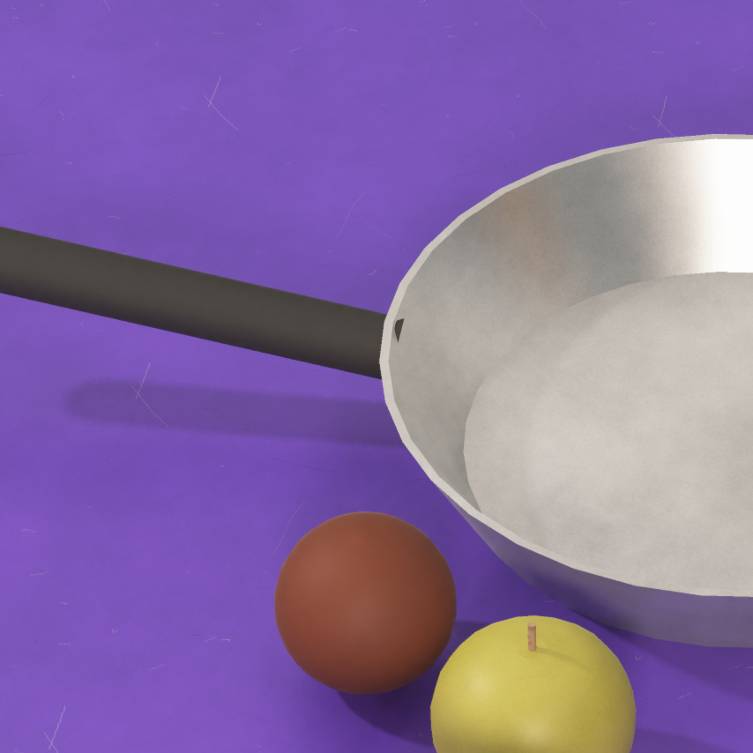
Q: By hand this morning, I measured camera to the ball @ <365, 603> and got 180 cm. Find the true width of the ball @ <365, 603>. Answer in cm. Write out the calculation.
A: Depth ~ 180.0 cm (given)
Edges: (274, 603), (456, 603)
Size in the image = 456 - 274 = 182 px
Focal length ~ 4120 px
Actual size = depth * size in the image / focal length = 180.0 * 182 / 4120 = 8.0 cm
